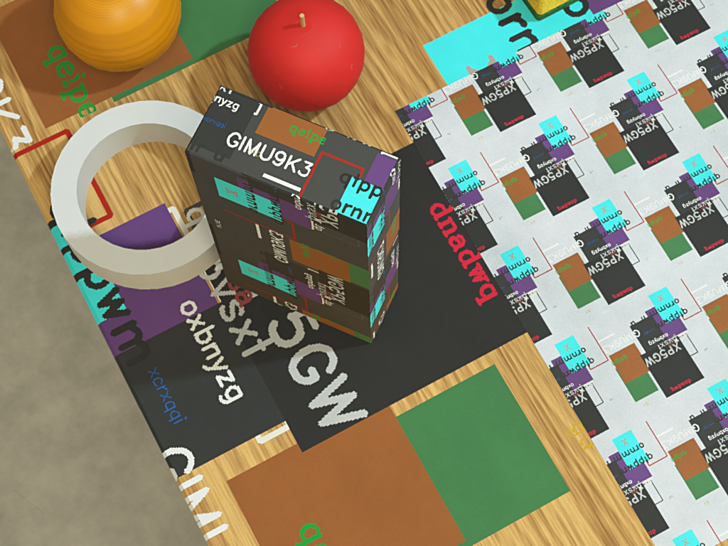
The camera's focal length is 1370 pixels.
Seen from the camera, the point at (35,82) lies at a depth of 80.2 centimeters.
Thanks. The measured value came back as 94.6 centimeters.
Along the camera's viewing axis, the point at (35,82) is 94.6 centimeters out.
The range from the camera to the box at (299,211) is 71.1 centimeters.
